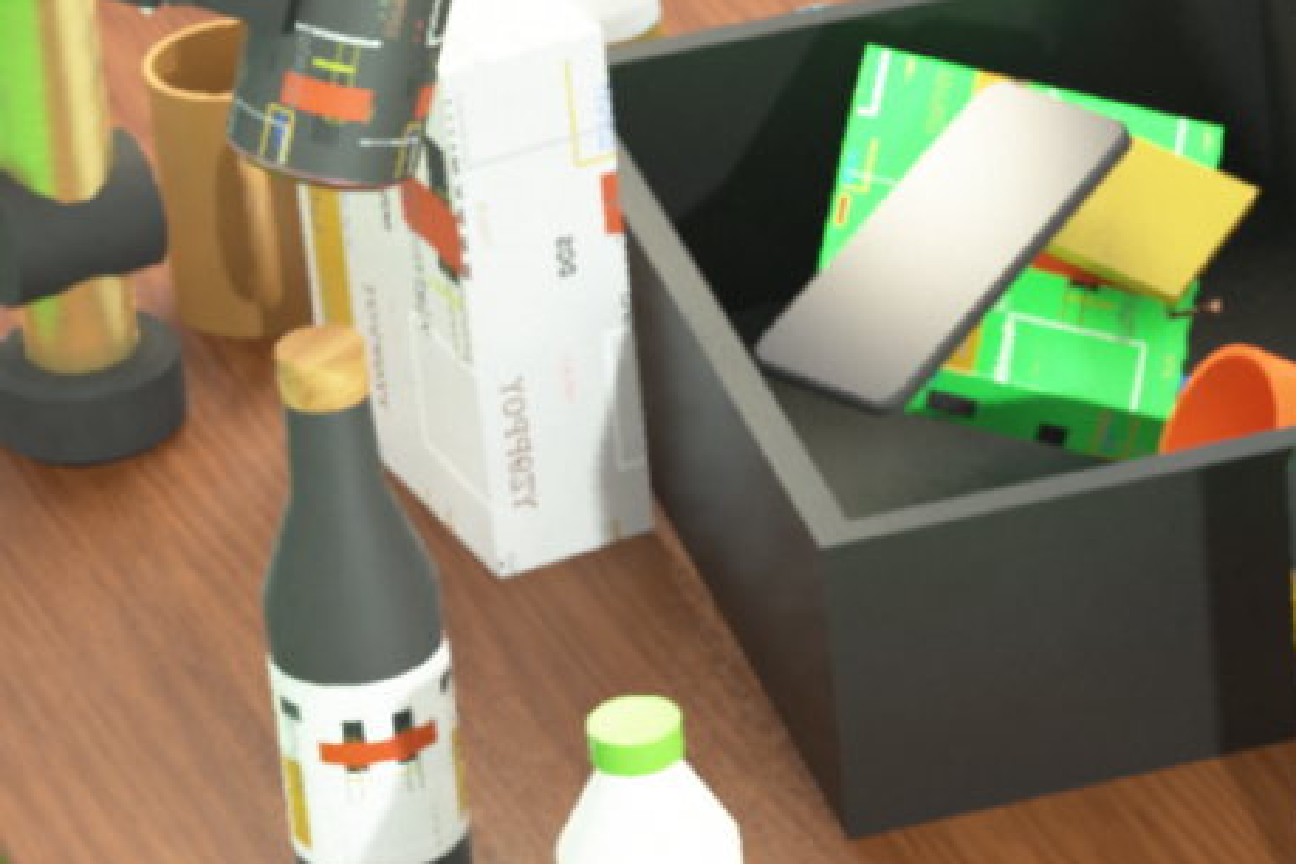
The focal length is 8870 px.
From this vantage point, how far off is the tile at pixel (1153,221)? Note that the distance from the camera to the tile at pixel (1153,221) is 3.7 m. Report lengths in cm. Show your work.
Depth = 370.0 cm (from the question)
No estimate is needed, so the answer is 370.0 cm.
